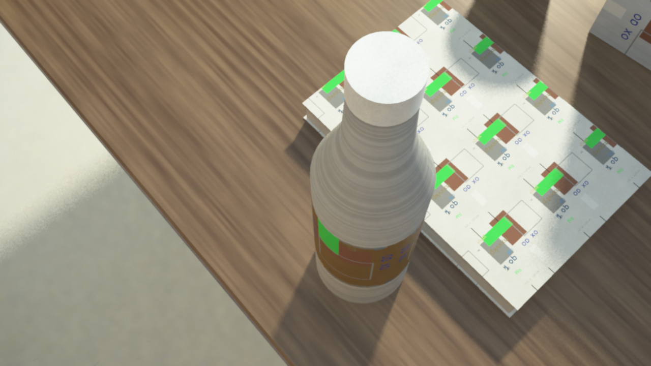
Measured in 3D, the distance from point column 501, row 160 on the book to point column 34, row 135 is 0.99 m.
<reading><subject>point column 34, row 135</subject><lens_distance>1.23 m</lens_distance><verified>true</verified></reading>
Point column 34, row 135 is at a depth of 1.23 m.
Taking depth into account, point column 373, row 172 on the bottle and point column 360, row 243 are 0.06 m apart.
